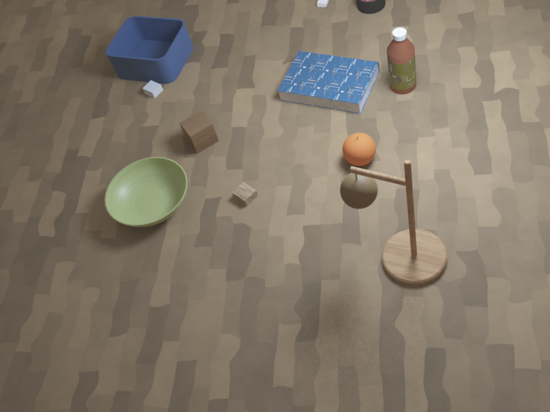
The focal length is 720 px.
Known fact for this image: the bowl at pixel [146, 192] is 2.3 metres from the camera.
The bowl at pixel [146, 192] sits 2.3 metres from the camera.
